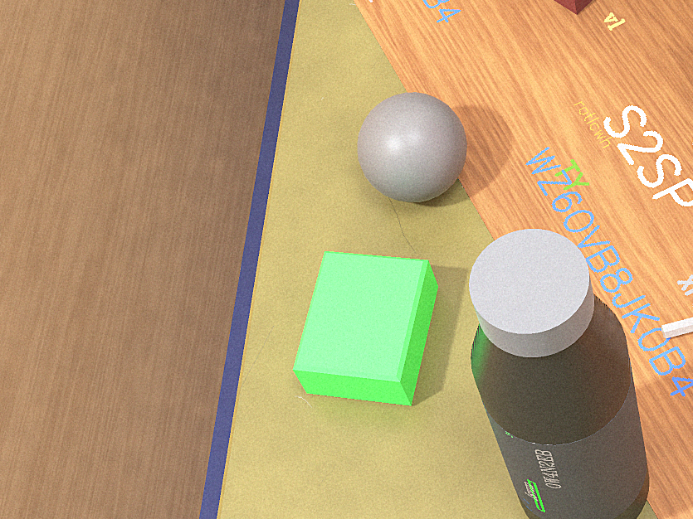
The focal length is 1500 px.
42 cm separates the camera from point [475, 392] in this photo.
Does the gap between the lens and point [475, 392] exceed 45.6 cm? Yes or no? No.
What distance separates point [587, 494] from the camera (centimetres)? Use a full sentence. The camera sees point [587, 494] at a depth of 36.1 cm.
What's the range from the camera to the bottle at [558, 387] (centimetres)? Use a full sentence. The bottle at [558, 387] has a depth from the camera of 31.8 cm.
